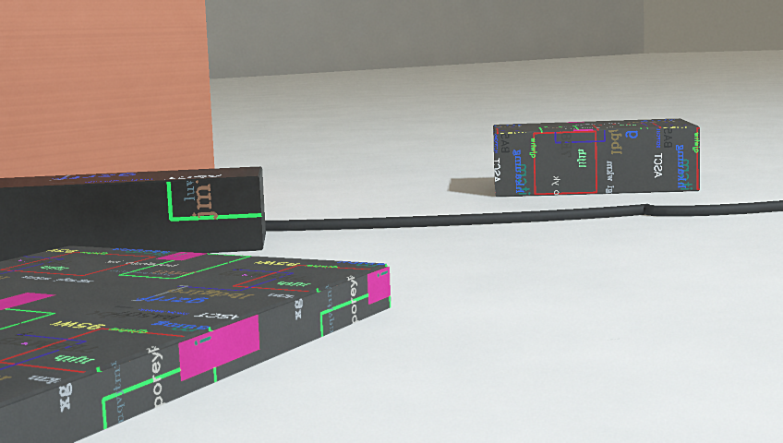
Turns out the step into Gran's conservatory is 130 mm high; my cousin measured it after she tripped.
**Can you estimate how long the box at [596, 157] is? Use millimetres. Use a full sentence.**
The longest visible dimension of the box at [596, 157] is 120 mm.

